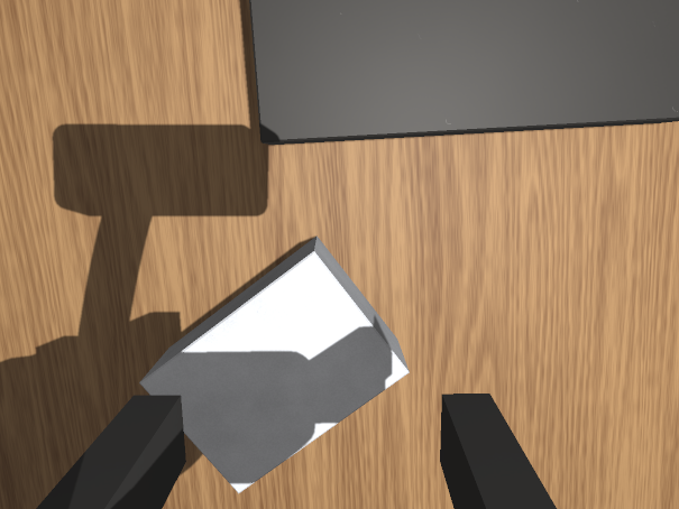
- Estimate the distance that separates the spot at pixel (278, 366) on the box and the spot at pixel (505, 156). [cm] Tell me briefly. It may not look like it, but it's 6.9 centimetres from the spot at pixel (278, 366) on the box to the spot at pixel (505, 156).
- I'll go with the given 6.9 centimetres.
